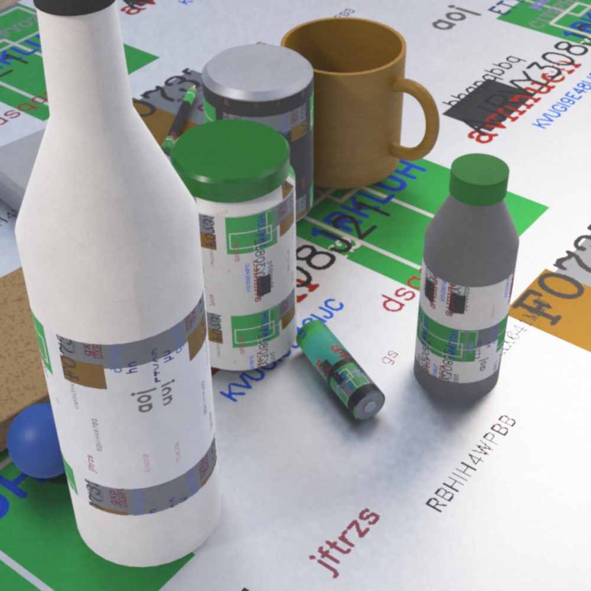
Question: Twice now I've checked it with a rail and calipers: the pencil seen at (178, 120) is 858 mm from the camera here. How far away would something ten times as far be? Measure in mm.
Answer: That comes to 8580 mm.

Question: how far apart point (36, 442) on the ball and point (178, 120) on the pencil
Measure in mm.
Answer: I get 369 mm.

